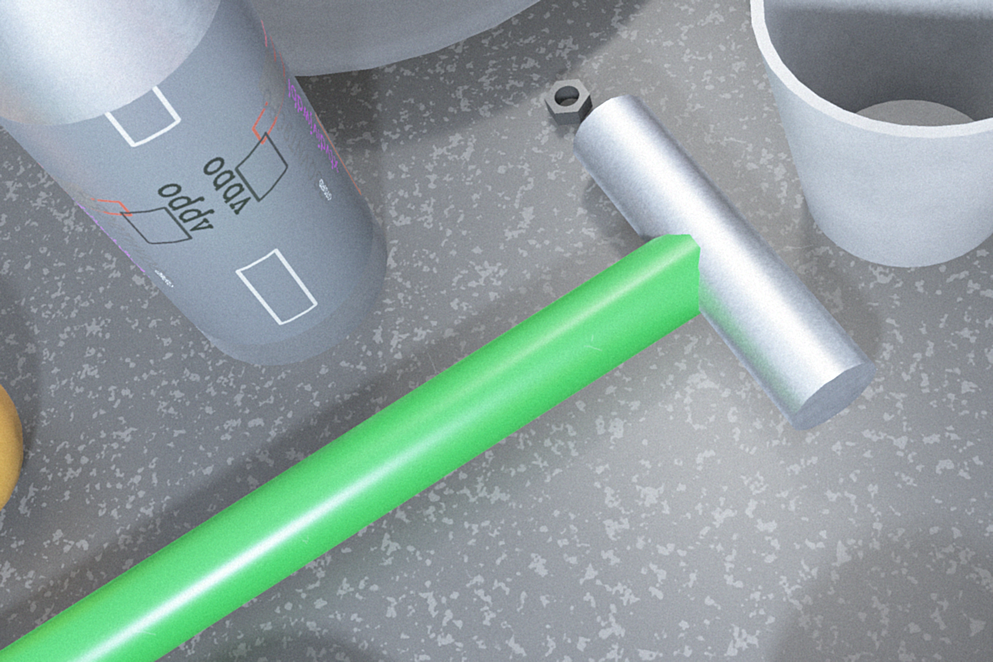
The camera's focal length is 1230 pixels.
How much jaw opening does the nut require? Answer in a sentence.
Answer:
My estimate is 1.4 cm.
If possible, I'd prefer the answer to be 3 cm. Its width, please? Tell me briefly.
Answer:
Around 1.4 cm, I'd say.
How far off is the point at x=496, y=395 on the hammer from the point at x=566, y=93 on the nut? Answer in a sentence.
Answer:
My estimate is 11.8 cm.
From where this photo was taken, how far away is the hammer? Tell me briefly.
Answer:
Close to 33.2 cm.
